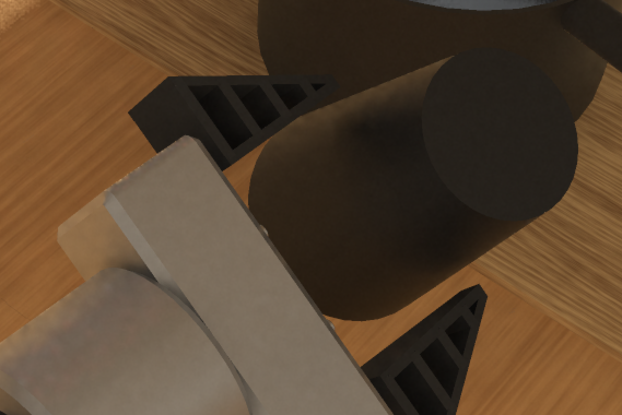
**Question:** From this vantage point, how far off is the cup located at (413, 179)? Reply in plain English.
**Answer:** The cup located at (413, 179) is at a depth of 19 inches.

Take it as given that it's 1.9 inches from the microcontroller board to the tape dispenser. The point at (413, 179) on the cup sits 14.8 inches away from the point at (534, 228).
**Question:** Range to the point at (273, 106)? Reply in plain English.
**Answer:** The distance between the lens and the point at (273, 106) is 19.7 inches.

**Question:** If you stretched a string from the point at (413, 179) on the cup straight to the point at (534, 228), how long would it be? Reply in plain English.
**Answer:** The distance from the point at (413, 179) on the cup to the point at (534, 228) is 14.8 inches.

